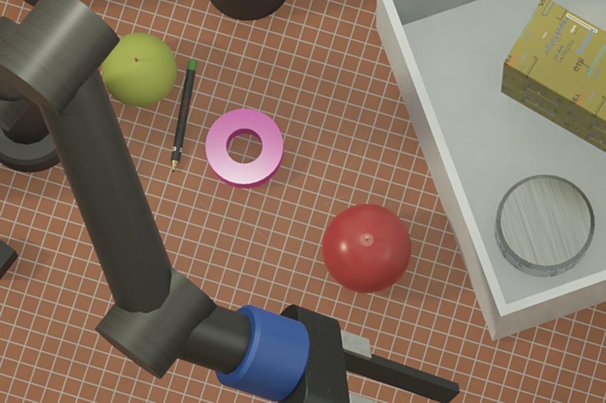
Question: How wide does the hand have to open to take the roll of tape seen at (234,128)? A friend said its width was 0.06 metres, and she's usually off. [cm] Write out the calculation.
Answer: Distance ≈ 216.1 cm
Edge pixels: (207, 154), (282, 143)
Size in the image = √((282 − 207)² + (154 − 143)²) = 76 px
Focal length ≈ 2490 px
Real size = distance × size in the image ÷ focal length = 216.1 × 76 ÷ 2490 = 6.6 cm
